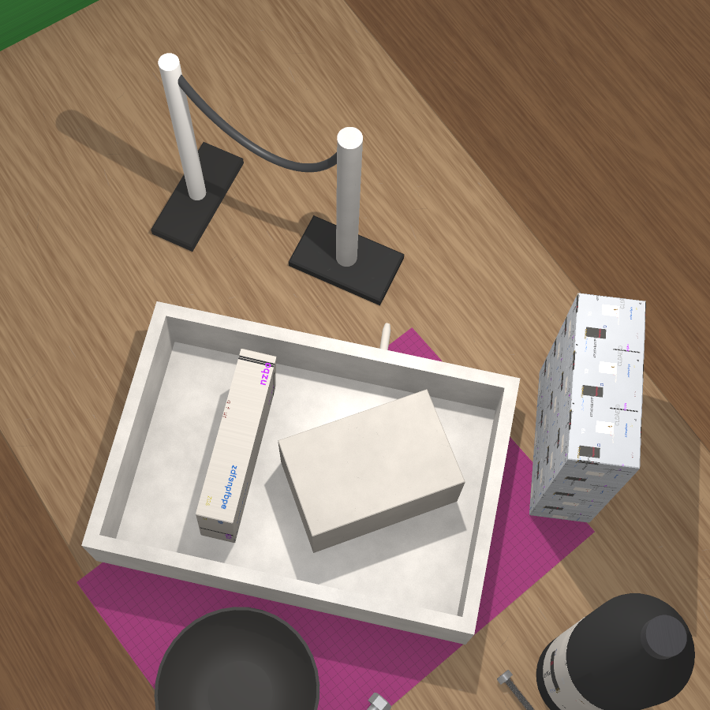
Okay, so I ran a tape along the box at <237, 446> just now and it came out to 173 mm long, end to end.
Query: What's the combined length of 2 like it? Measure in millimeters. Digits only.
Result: 346
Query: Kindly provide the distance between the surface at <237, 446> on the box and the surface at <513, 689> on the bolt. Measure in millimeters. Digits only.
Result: 328
